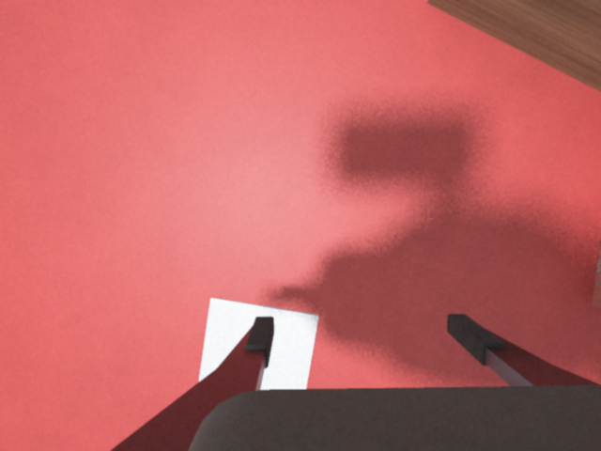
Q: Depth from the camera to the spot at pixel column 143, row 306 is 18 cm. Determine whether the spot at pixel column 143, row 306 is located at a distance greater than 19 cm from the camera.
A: No.
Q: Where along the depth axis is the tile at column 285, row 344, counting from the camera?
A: Depth: 18 cm.
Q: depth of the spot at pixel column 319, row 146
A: 17 cm.
